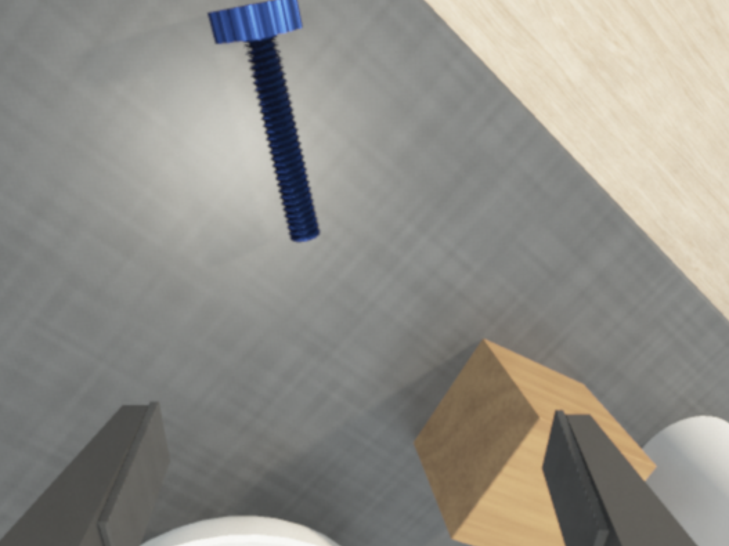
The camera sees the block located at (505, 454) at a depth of 20.1 cm.
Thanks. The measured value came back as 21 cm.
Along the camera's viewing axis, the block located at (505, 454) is 21 cm out.
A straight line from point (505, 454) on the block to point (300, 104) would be 13.1 cm long.
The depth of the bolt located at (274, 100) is 18.7 cm.
